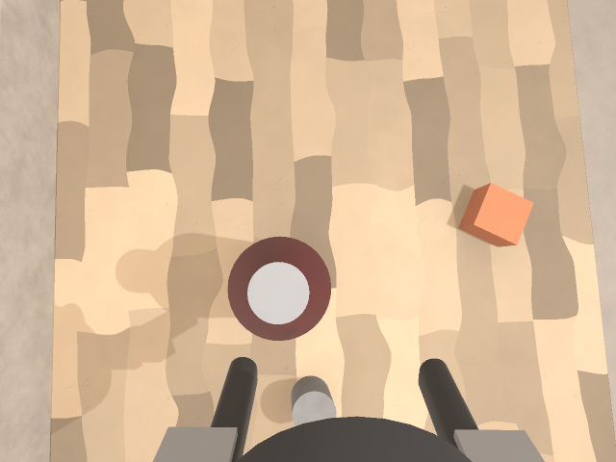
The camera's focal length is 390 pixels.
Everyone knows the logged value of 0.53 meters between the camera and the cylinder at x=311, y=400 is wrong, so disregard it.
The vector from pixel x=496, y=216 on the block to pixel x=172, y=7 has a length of 0.361 meters.
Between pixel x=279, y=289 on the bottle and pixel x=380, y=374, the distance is 0.211 meters.
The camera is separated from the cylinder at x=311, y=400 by 0.307 meters.
